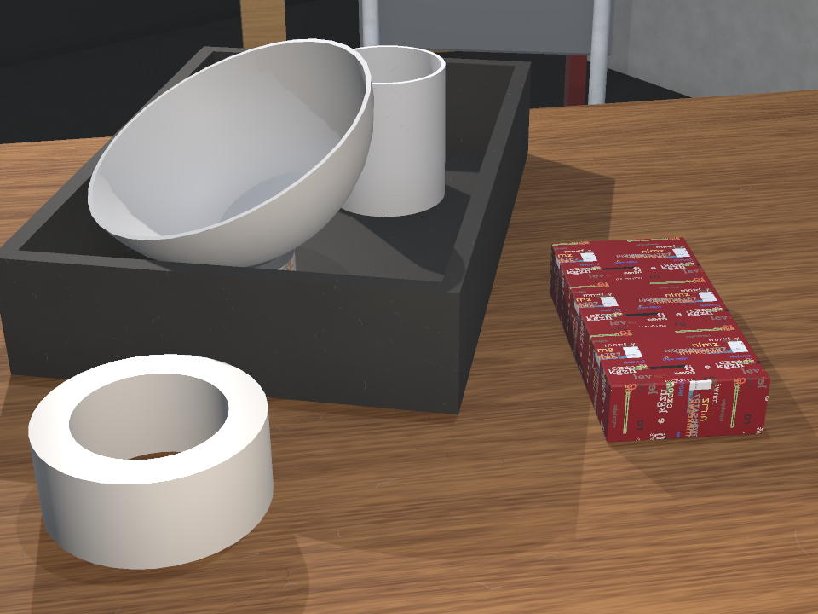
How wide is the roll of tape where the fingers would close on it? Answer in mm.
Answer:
109 millimeters
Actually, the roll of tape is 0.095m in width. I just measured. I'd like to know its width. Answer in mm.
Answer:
95 millimeters
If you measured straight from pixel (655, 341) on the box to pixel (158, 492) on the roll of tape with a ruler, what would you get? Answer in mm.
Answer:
248 millimeters
